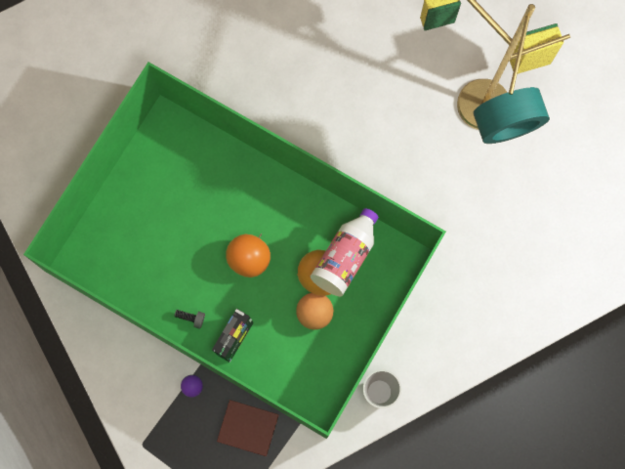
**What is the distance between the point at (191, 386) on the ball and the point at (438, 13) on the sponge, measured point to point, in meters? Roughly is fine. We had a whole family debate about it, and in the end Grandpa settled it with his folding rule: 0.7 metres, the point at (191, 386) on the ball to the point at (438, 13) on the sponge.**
0.7

